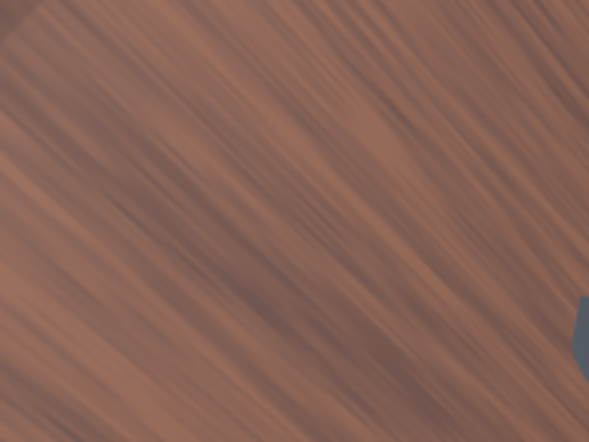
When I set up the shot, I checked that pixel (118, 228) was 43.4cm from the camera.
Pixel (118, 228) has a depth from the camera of 43.4cm.
